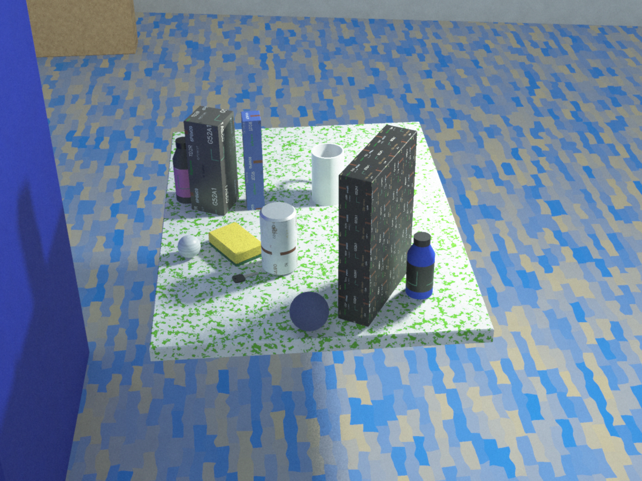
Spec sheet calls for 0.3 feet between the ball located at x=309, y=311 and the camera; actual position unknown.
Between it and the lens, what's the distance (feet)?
The depth is 5.2 feet.
